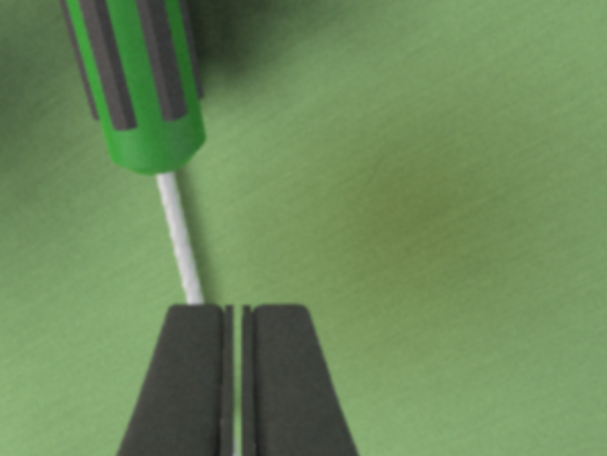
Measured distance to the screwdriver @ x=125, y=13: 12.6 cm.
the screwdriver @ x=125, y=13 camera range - 12.6 cm
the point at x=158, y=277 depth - 18.8 cm
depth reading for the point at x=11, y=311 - 18.9 cm
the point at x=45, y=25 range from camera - 14.8 cm
